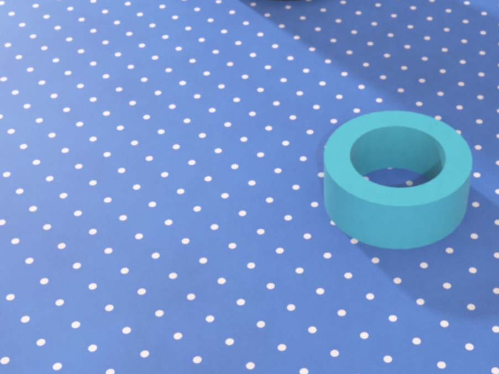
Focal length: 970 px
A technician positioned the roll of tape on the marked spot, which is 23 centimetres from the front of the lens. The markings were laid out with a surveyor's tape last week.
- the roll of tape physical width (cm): 3.6
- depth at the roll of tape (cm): 23
